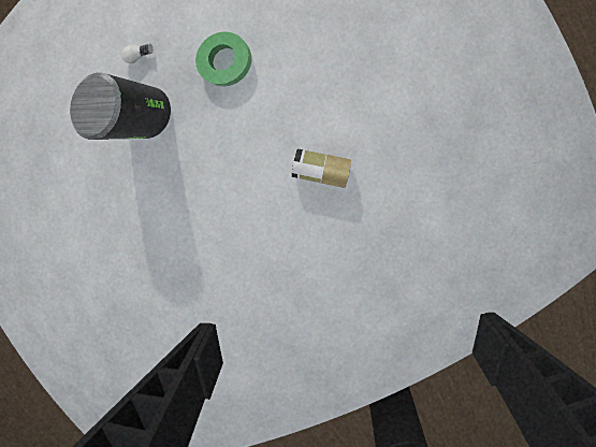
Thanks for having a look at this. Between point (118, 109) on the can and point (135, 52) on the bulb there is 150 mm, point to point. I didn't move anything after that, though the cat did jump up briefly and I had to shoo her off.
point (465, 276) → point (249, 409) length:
421 mm
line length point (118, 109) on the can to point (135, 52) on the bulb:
150 mm
